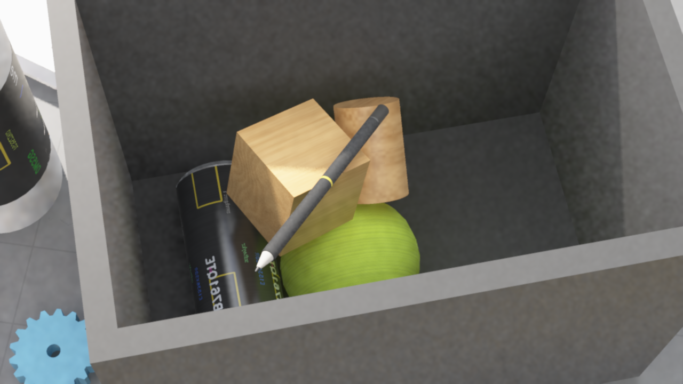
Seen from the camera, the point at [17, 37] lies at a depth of 813 millimeters.
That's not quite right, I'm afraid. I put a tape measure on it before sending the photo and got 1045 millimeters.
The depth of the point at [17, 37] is 1045 millimeters.
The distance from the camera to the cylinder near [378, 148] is 888 millimeters.
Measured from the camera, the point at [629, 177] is 864 millimeters away.
